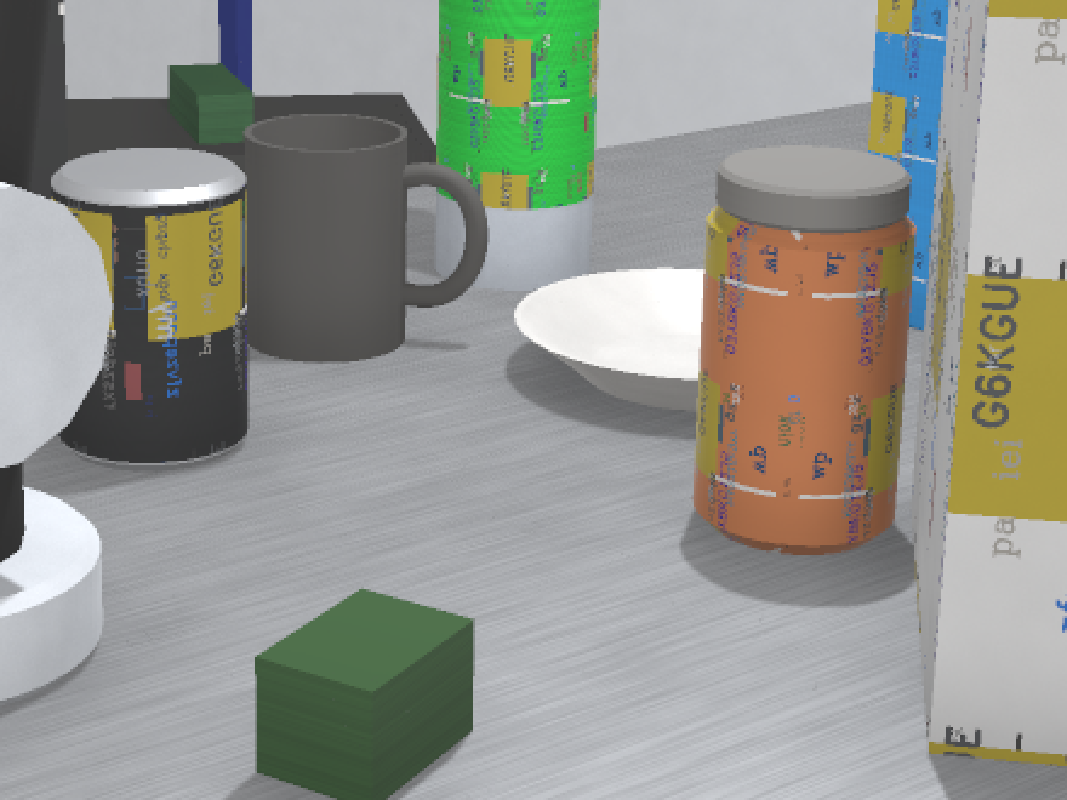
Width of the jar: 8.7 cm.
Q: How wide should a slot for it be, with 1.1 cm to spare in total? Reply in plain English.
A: It works out to 9.8 cm.
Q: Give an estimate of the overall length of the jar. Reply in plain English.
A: 17.8 cm.
